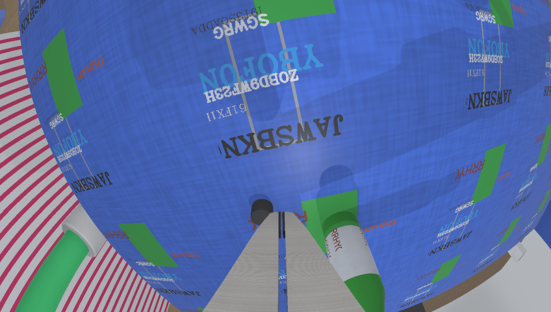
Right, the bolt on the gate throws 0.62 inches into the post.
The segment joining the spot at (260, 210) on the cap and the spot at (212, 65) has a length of 5 inches.
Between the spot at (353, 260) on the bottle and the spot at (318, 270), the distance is 4 inches.
